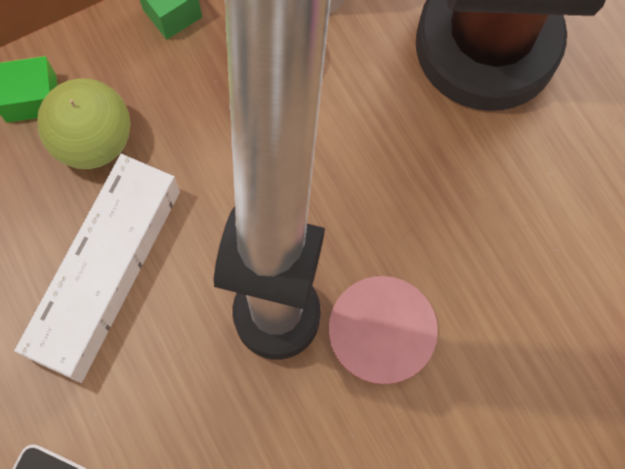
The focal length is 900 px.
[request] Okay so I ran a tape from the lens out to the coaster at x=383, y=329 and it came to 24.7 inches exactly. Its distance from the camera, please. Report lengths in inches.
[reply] 24.7
